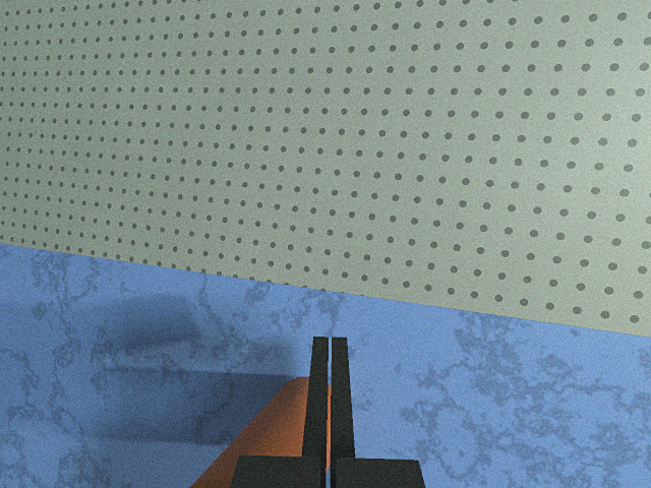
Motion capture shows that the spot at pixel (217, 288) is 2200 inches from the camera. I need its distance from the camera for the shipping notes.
2200 inches can't be right. It looks like about 7.3 inches.
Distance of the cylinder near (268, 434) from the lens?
~4.8 inches
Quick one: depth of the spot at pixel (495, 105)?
~5.8 inches
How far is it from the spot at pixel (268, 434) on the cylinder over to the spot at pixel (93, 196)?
~7 inches
